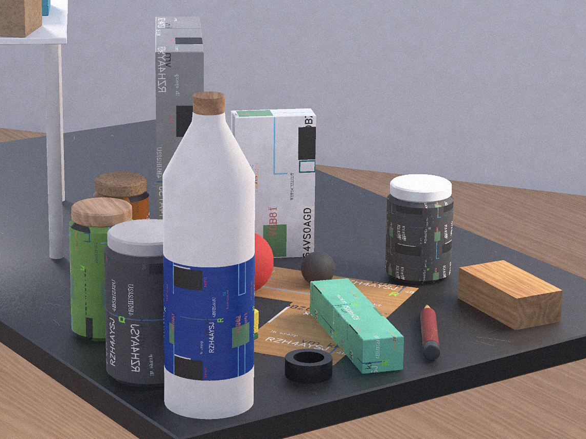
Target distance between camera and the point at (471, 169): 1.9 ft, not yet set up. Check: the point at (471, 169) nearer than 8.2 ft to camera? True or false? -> False.
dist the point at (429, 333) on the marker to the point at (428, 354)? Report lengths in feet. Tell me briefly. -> Close to 0.1 ft.
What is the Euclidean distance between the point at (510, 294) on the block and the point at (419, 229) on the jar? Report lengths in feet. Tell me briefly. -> Close to 0.5 ft.
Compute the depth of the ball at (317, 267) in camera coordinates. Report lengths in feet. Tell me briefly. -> 7.1 ft from the camera.
